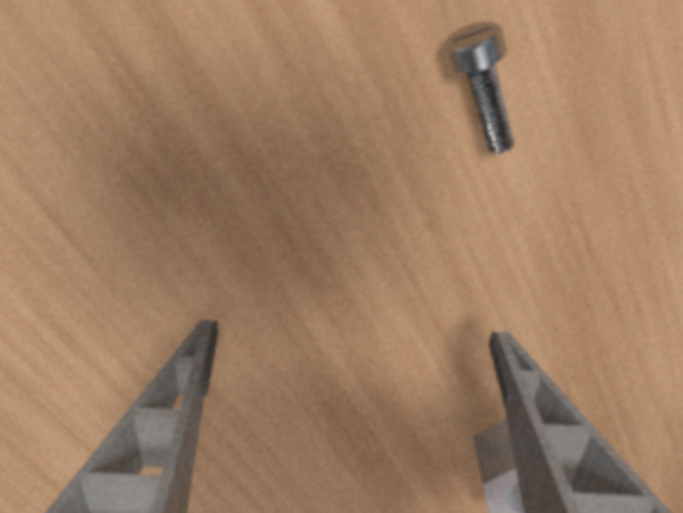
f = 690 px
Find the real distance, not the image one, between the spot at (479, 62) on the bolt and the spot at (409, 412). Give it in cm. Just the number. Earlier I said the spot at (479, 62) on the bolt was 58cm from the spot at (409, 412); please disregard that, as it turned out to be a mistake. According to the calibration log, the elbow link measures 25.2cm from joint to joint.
11.6

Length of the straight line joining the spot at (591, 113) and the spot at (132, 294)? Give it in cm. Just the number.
12.1

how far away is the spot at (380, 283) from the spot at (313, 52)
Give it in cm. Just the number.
6.5

